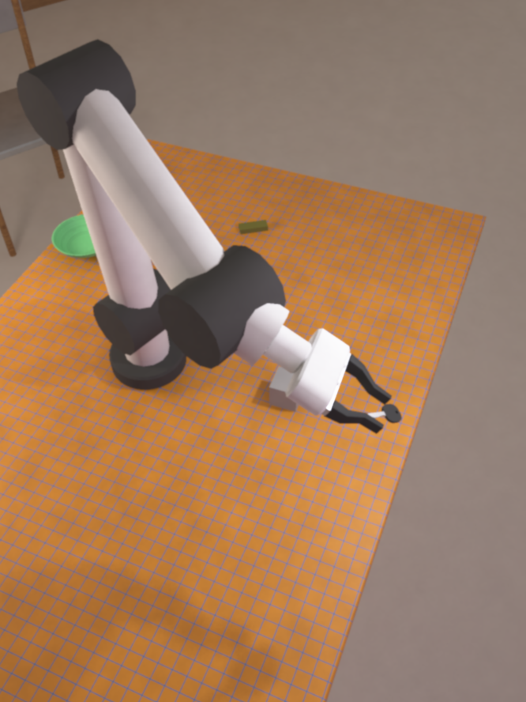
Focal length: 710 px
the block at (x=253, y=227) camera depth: 155cm.
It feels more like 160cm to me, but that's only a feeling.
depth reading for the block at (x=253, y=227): 155cm.
